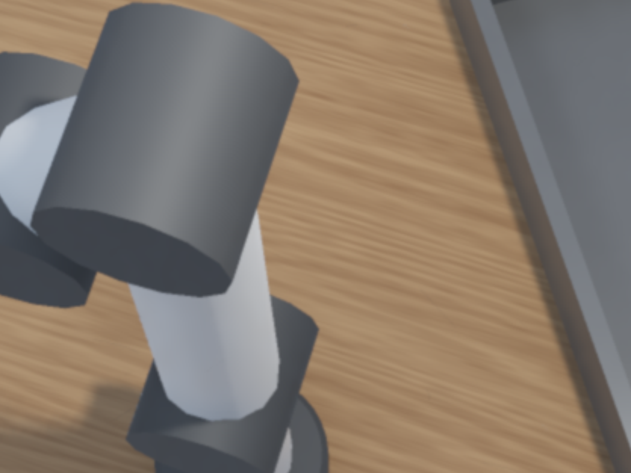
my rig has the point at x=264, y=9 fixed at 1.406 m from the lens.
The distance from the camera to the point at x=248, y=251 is 0.874 m.
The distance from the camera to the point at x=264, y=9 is 1.406 m.
